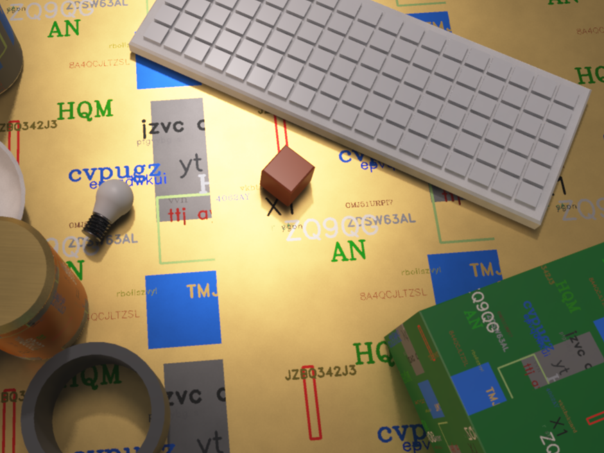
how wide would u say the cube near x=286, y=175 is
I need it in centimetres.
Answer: 3.2 centimeters
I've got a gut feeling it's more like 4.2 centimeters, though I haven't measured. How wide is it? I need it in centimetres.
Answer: 3.2 centimeters
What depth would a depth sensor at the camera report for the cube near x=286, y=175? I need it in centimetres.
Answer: 49.7 centimeters
